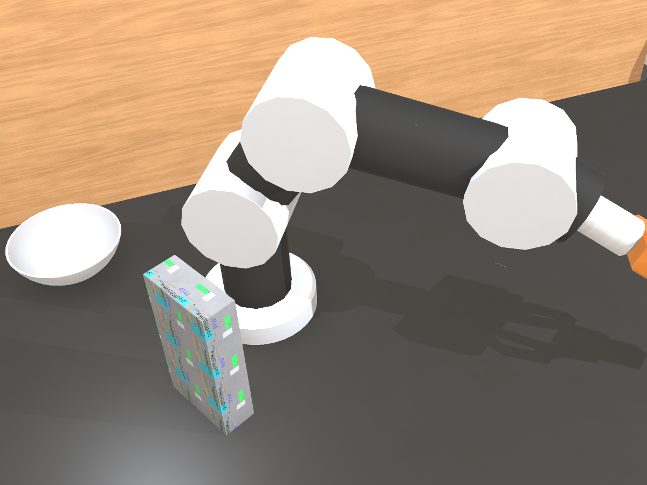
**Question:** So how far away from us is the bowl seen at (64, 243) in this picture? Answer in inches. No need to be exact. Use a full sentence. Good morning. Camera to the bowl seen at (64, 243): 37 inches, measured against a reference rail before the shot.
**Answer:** The distance between the lens and the bowl seen at (64, 243) is 37 inches.

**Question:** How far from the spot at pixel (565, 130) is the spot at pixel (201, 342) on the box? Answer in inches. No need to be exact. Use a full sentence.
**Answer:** As the crow flies, the spot at pixel (201, 342) on the box to the spot at pixel (565, 130) is 14 inches.

